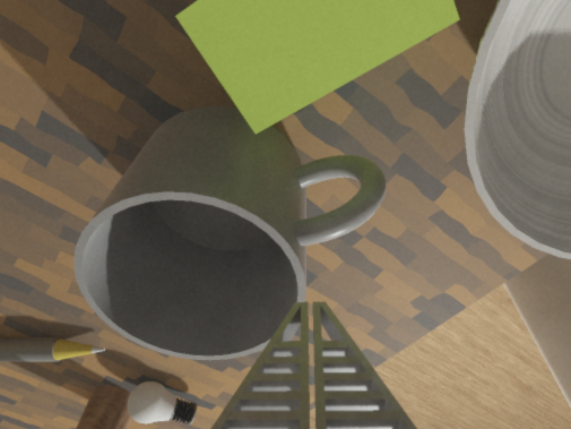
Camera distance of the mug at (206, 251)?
Approximately 23.5cm.
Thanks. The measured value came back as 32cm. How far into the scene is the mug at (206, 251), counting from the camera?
32cm.
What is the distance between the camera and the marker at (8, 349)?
Approximately 38.7cm.
